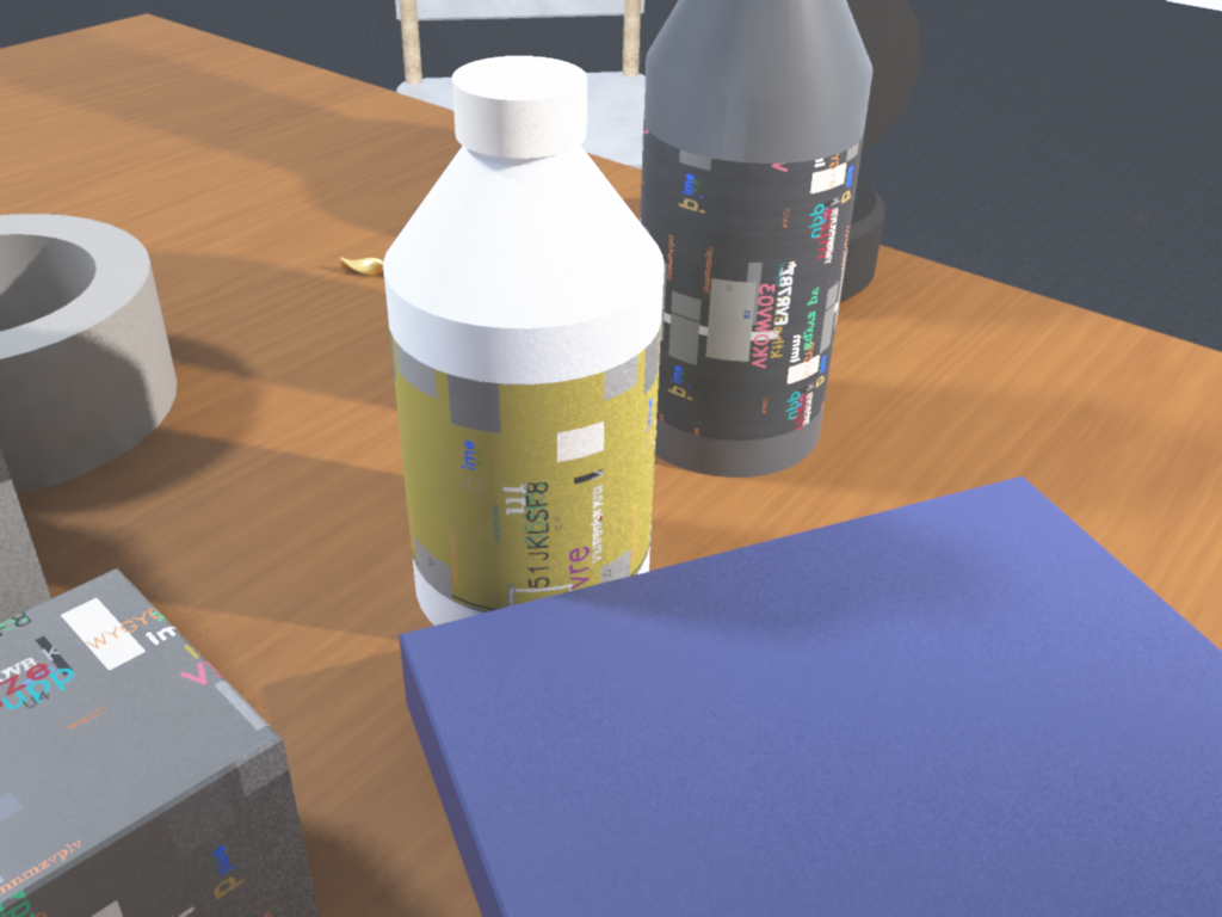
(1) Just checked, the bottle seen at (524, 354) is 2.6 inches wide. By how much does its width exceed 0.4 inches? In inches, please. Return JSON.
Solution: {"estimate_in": 2.2}
